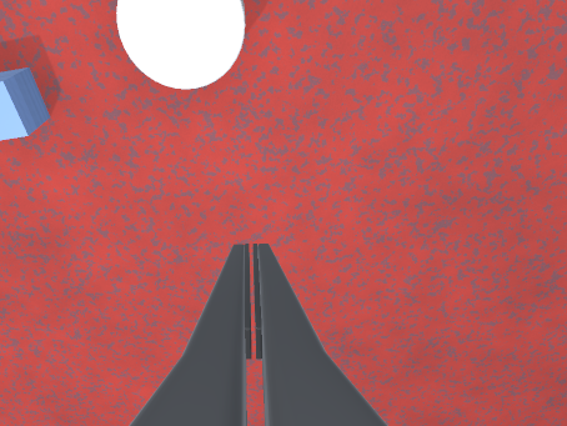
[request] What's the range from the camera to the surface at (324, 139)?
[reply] That's 24.8 centimetres.
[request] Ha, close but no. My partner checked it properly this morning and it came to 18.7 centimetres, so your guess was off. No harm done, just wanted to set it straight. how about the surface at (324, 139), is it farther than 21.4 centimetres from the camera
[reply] Nope
